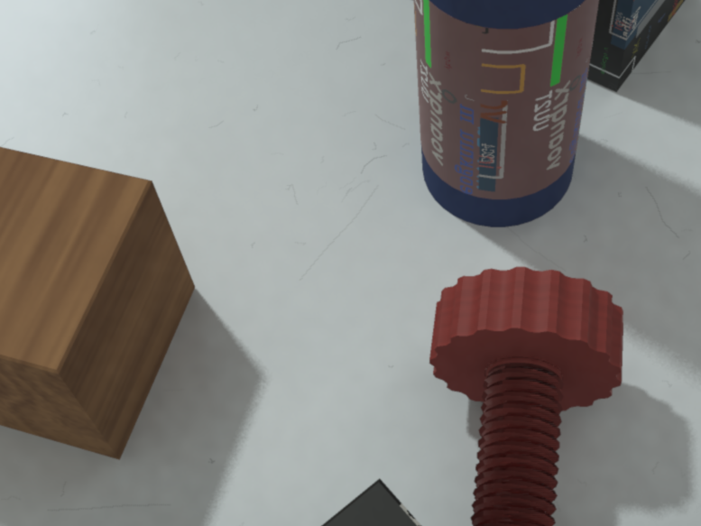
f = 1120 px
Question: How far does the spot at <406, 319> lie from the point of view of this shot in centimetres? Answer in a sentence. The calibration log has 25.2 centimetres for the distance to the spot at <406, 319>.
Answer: The depth is 25.2 centimetres.

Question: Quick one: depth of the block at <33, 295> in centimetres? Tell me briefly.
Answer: 21.1 centimetres.

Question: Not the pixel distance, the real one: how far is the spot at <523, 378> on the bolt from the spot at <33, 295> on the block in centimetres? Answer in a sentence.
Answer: I get 9.4 centimetres.

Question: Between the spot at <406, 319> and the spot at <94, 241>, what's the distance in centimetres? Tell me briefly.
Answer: Straight line: 7.3 centimetres.

